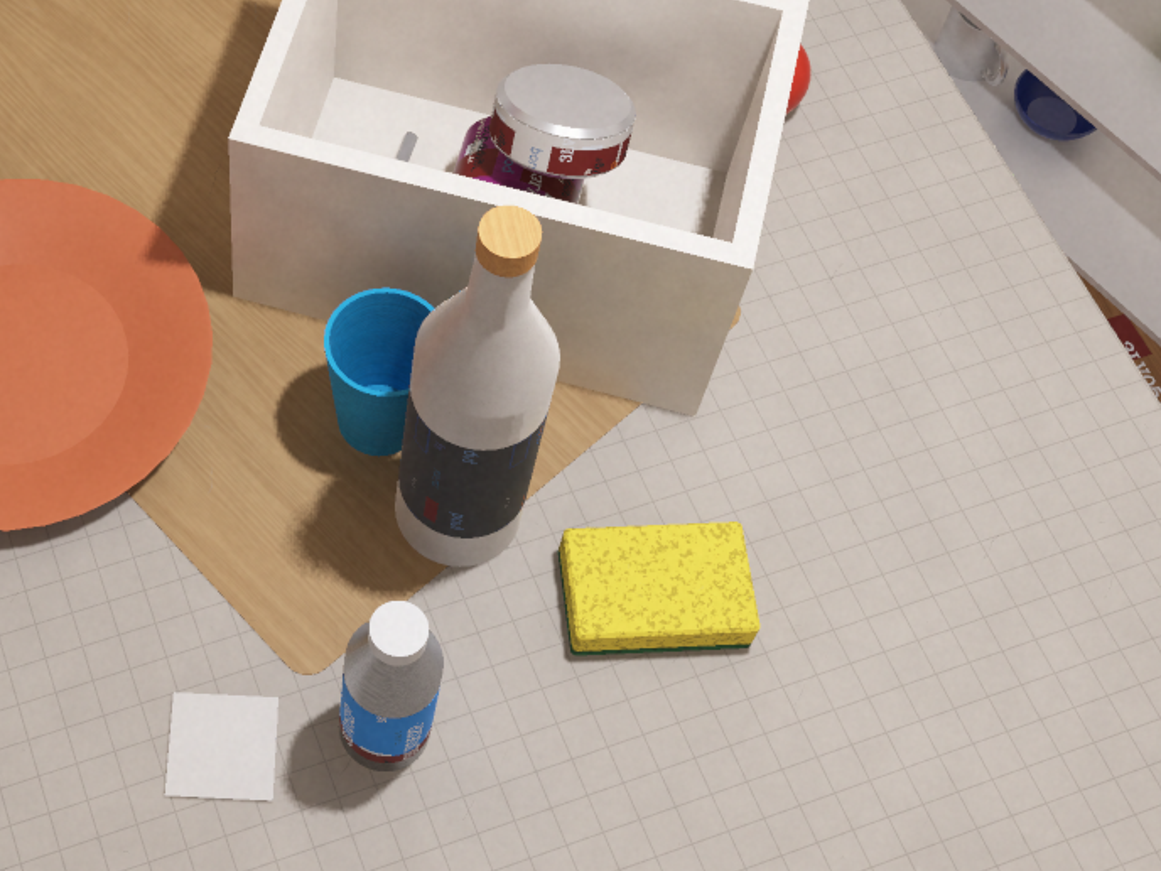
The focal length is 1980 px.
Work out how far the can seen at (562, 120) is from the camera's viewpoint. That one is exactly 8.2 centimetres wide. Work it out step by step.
Actual size = 8.2 cm (given)
Edges: (495, 104), (629, 138)
Apparent size = sqrt((629 - 495)^2 + (138 - 104)^2) = 138 px
Distance from the camera = focal length * actual size / apparent size = 1980 * 8.2 / 138 = 117.7 cm
